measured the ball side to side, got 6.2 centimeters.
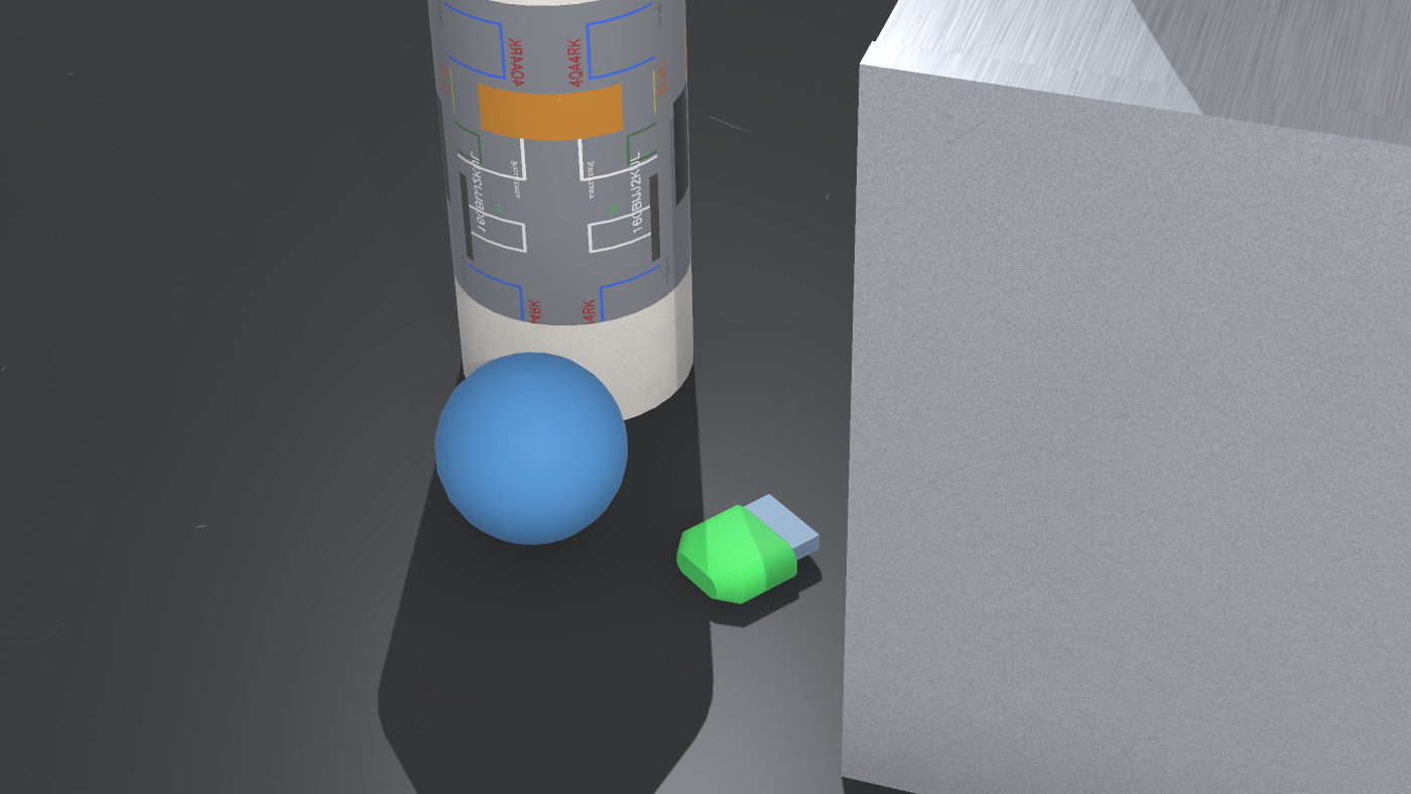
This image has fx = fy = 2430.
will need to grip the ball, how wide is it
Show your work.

Real span ~ 6.2 cm (as stated)
Answer: 6.2 cm
